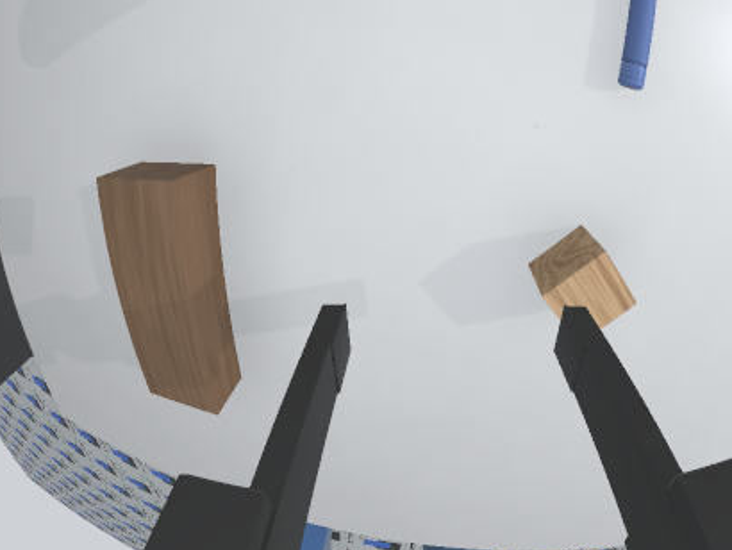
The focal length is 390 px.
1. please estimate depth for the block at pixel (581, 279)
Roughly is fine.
The block at pixel (581, 279) sits about 11 cm away.
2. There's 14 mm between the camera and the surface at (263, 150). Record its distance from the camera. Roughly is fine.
It looks closer to 14 cm, so I'd double-check that 14 mm.
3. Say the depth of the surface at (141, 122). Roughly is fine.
I'd estimate 15 cm.
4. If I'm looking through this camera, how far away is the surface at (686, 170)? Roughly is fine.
Its depth is about 11 cm.
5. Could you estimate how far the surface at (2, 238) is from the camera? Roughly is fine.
Its depth is about 21 cm.
